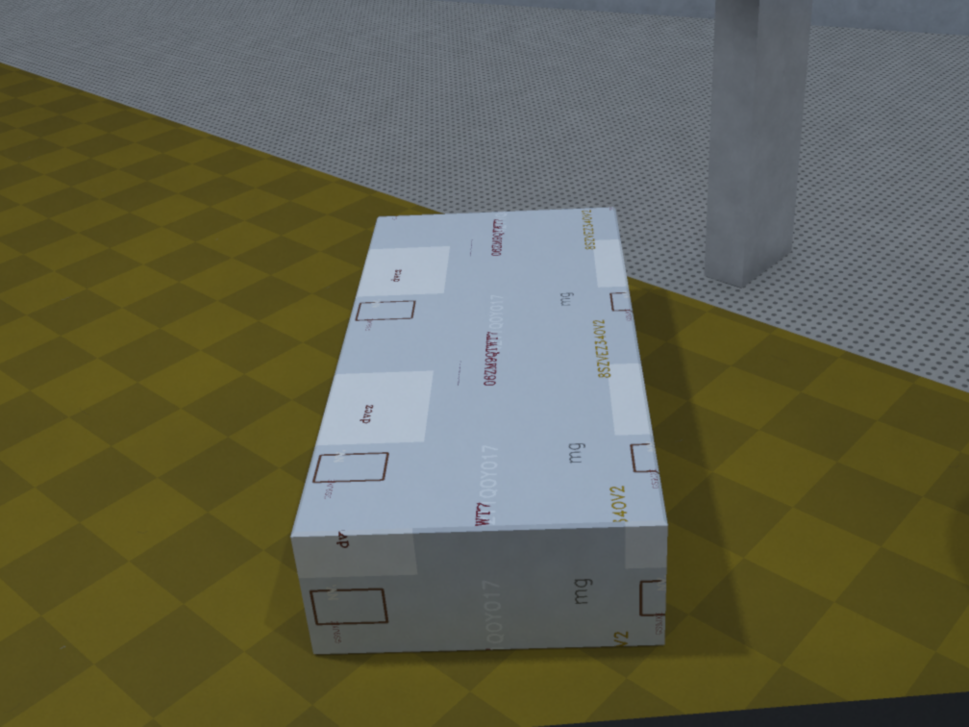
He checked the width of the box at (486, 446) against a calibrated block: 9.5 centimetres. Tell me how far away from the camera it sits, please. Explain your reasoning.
Physical span ~ 9.5 cm (your figure)
Edge pixels: (318, 434), (650, 425)
Apparent span = sqrt((650 - 318)**2 + (434 - 425)**2) = 332 px
Focal length ~ 1110 px
Distance from the camera = focal length * physical span / apparent span = 1110 * 9.5 / 332 = 31.8 cm
